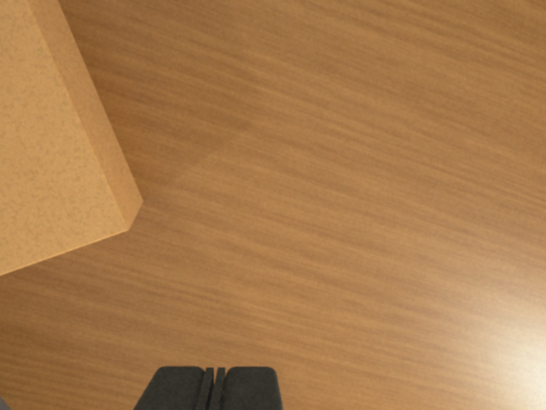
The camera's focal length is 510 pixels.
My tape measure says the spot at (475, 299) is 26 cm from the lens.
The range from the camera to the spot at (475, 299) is 26 cm.
